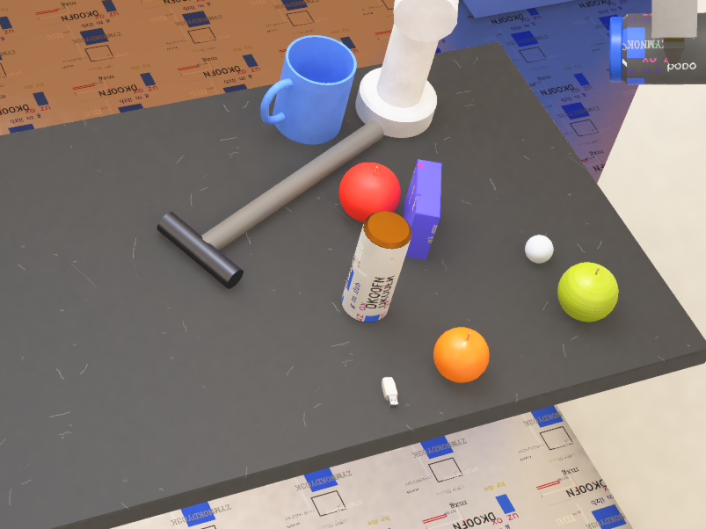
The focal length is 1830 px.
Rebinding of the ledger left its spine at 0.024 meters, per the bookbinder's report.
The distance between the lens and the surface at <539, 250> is 2.12 meters.
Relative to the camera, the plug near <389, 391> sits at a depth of 1.97 meters.
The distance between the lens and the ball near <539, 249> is 2.12 meters.
